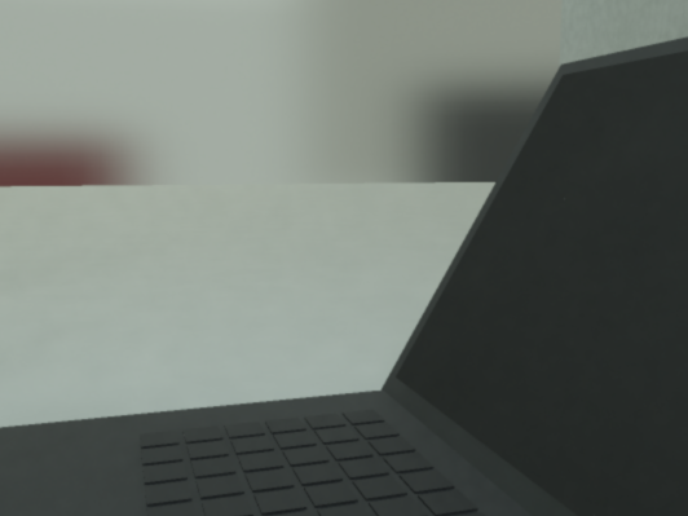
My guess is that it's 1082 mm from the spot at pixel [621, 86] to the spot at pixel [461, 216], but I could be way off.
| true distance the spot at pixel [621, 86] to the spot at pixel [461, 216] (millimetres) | 1450 |
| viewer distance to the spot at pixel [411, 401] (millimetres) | 368 |
